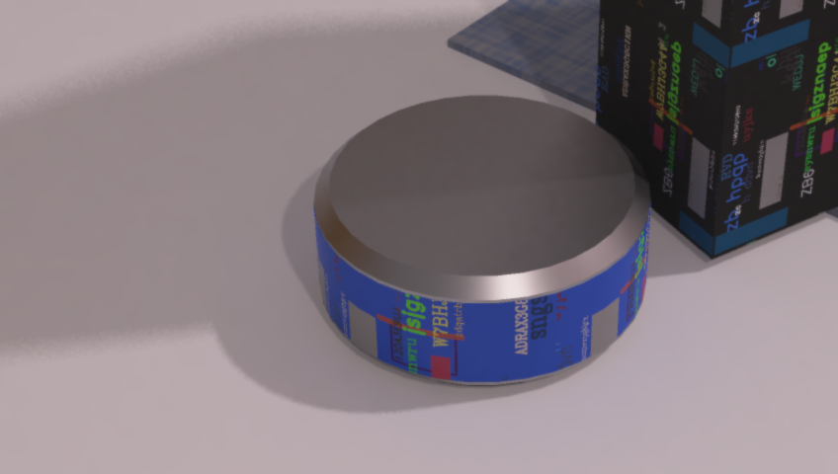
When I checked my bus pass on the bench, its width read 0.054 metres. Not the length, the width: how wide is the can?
0.082 metres

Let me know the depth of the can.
0.456 metres

